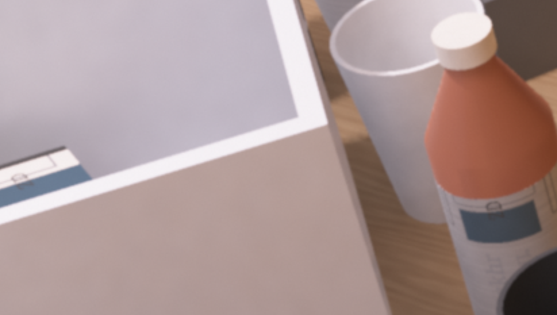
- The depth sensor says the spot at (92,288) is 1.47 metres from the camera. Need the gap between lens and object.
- 1.47 metres.
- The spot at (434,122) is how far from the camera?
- About 1.53 metres.
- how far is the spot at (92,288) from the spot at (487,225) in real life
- About 0.21 metres.
